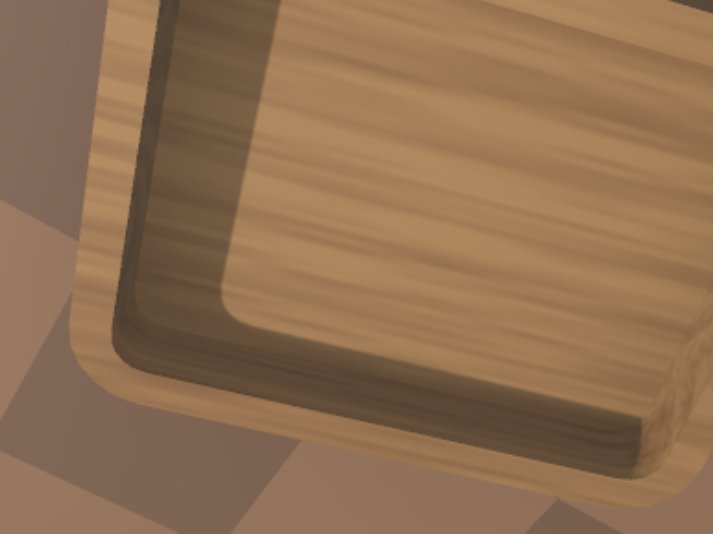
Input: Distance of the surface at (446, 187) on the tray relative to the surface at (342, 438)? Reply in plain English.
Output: It comes to 5 cm.
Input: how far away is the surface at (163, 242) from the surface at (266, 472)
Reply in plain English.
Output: Just about 5.8 cm.
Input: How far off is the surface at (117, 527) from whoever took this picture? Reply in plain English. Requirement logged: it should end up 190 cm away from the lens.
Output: About 20.8 cm.
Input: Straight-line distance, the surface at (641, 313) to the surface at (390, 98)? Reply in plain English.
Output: Around 6.4 cm, point to point.
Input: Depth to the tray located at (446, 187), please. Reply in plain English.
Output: Estimated at 16.3 cm.
